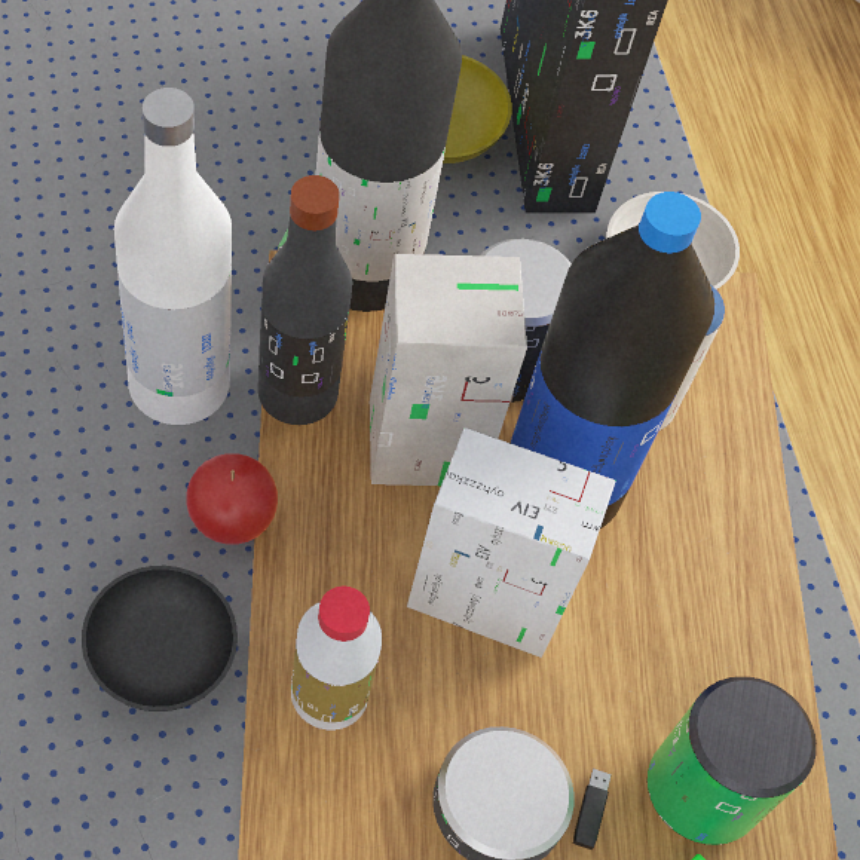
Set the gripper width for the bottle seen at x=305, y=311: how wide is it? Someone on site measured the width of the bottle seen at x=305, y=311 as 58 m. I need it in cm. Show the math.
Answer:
58 m can't be right, so I'll go by the picture.
Depth ≈ 102.1 cm
Edge pixels: (261, 297), (349, 302)
Size in the image = √((349 - 261)² + (302 - 297)²) = 88 px
Focal length ≈ 1550 px
Real size = depth · size in the image / focal length = 102.1 · 88 / 1550 = 5.8 cm
